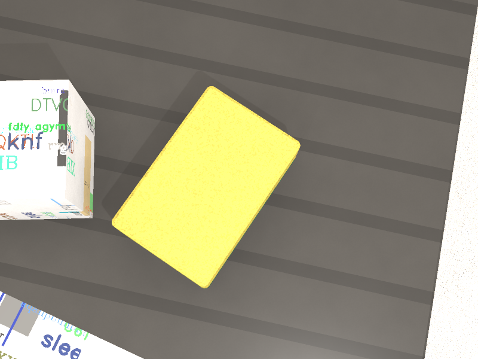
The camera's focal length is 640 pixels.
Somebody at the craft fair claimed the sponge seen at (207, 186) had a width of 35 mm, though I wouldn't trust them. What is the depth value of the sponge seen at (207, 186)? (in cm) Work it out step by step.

True size: about 6.9 cm
Endpoints: (160, 153), (255, 217)
Apparent size = sqrt((255 - 160)^2 + (217 - 153)^2) = 115 px
Depth = focal length * true size / apparent size = 640 * 6.9 / 115 = 38.4 cm
